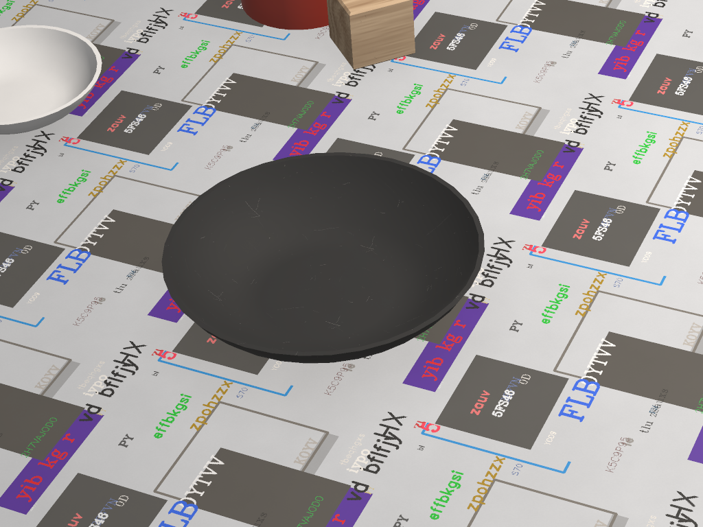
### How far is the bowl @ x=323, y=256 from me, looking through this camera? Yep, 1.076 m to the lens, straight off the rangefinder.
1.076 m.

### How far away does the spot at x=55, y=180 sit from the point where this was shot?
Approx. 1.155 m.

